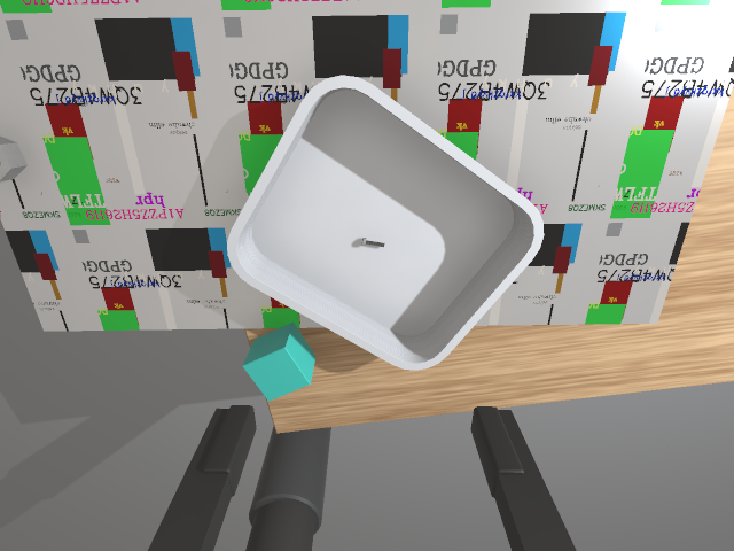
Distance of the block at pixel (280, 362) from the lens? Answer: Around 365 millimetres
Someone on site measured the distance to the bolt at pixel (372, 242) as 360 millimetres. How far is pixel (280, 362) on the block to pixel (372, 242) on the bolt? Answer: Around 137 millimetres
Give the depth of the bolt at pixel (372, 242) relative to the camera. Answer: 360 millimetres
